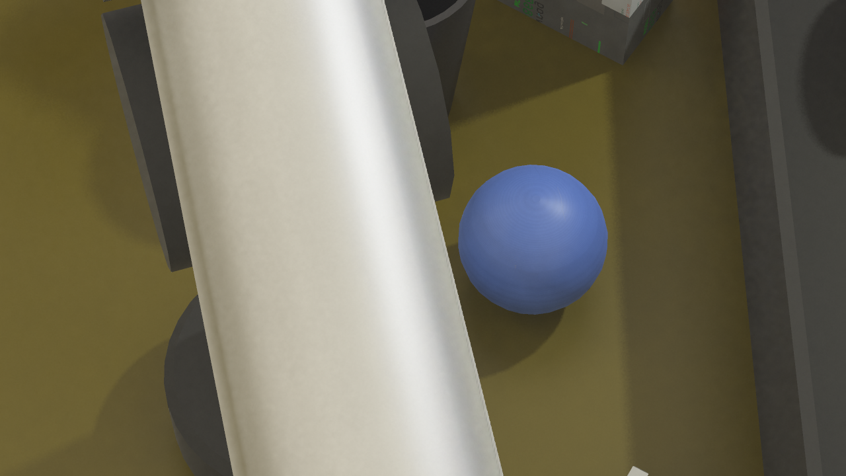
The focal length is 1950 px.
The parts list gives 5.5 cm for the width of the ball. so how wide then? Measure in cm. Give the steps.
Actual size = 5.5 cm (as stated)
Answer: 5.5 cm
